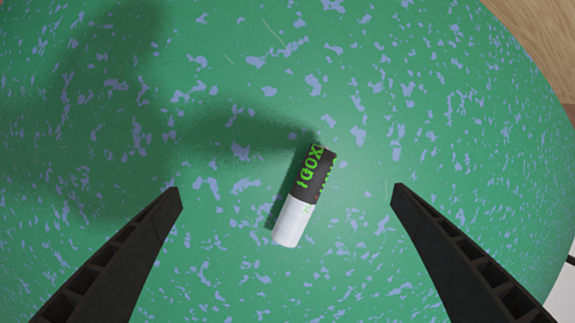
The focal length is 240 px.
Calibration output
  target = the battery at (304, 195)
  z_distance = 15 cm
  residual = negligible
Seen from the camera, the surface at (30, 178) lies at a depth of 13 cm.
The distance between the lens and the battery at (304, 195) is 15 cm.
